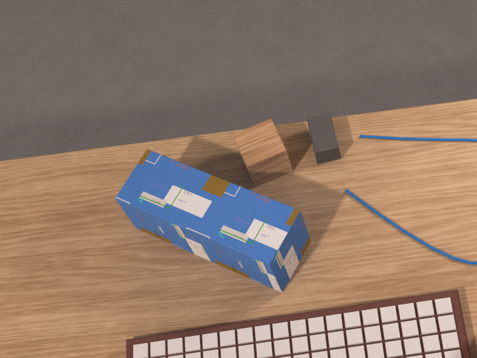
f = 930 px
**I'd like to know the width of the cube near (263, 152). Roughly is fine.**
I'd estimate 5 cm.

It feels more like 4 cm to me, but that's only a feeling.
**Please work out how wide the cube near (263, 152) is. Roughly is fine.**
Close to 5 cm.

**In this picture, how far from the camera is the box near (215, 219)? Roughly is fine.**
Looks like 98 cm.

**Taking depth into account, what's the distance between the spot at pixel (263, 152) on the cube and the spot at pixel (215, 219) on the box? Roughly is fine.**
I'd say 11 cm.

